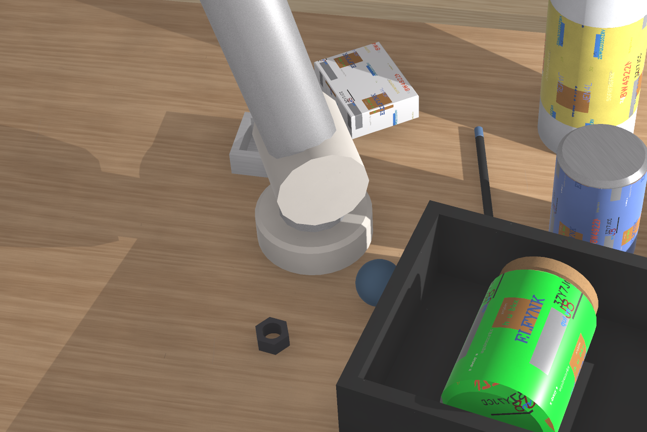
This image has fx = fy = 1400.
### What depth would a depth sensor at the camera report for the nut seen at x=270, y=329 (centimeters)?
around 114.6 centimeters

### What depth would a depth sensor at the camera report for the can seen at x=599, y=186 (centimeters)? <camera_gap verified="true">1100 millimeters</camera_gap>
110 centimeters

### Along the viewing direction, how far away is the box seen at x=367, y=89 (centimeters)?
around 131 centimeters

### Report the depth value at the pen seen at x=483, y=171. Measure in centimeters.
around 125.7 centimeters

